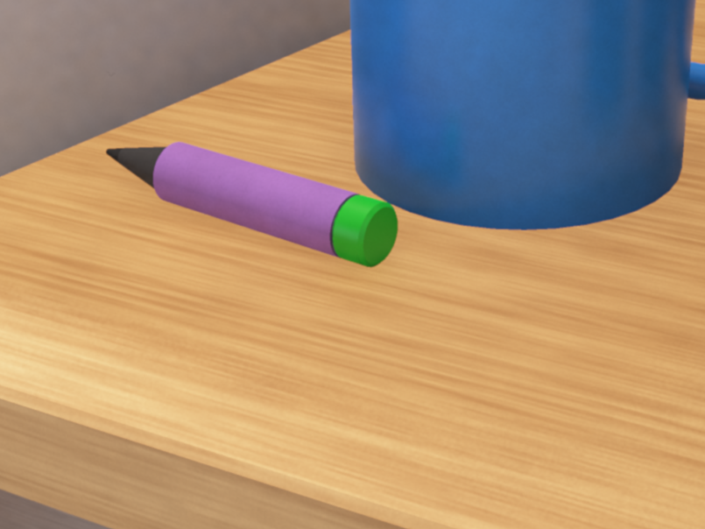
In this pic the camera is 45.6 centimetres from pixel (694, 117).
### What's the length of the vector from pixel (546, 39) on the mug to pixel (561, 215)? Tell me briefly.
Straight line: 4.8 centimetres.

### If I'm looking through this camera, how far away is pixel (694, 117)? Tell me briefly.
45.6 centimetres, going by the figure you gave.

